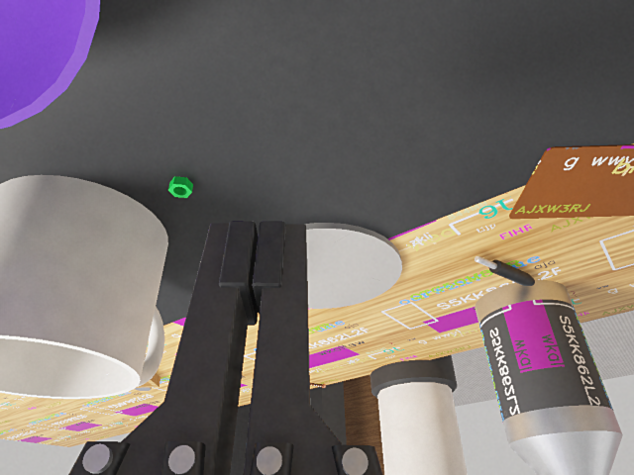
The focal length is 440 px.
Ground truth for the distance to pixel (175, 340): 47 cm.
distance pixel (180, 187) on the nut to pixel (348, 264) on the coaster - 14 cm.
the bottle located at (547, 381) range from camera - 33 cm.
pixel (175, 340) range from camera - 47 cm.
